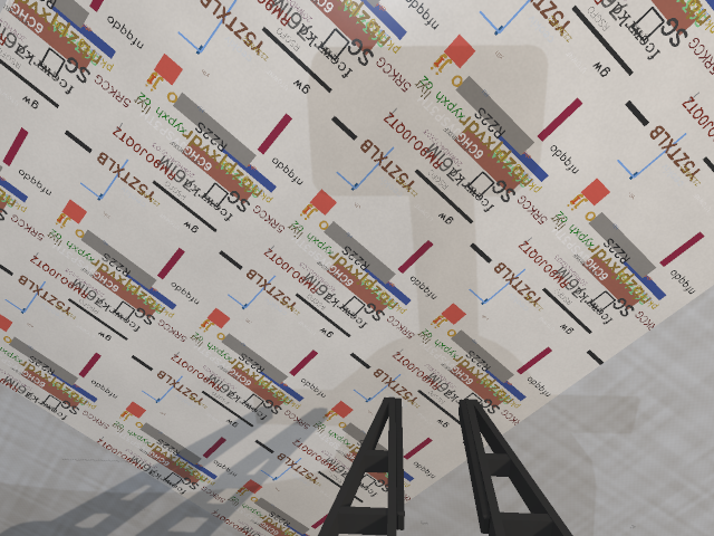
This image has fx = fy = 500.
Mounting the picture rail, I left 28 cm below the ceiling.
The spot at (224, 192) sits 15.8 cm from the camera.
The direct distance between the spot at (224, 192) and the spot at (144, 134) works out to 2.9 cm.
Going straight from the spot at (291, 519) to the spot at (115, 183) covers 15.6 cm.
